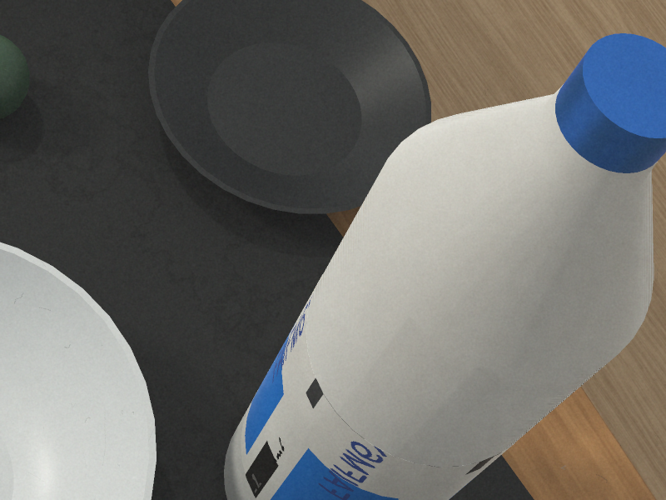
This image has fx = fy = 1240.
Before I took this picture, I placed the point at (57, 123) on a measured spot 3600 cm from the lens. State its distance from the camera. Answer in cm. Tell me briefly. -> About 60.9 cm, going by the photo. Is 3600 cm a typo?
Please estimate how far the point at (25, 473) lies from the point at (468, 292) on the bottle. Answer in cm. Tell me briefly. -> It's about 26.7 cm.
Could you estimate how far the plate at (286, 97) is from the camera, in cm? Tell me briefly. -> The camera is 64.7 cm from the plate at (286, 97).
